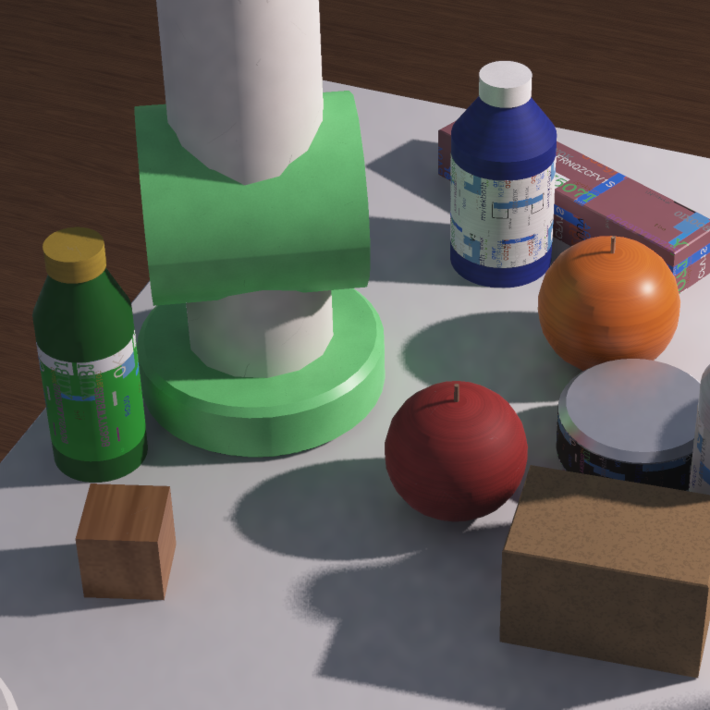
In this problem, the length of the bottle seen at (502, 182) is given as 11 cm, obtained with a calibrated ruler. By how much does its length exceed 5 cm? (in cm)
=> 6
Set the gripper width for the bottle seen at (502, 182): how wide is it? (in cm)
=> 4.8
